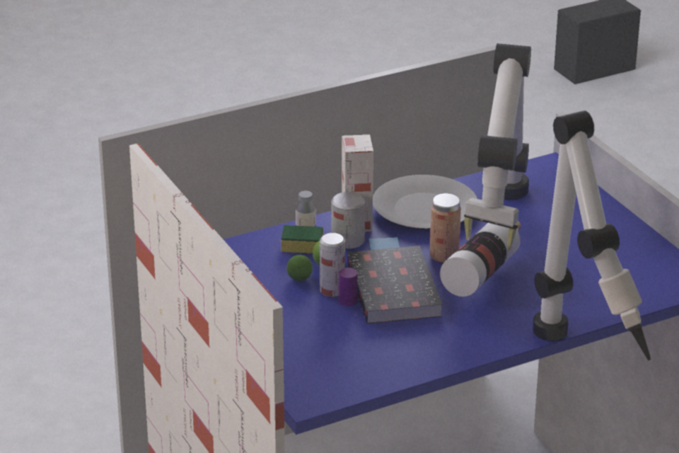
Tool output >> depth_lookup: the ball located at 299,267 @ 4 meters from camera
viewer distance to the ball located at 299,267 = 4 meters
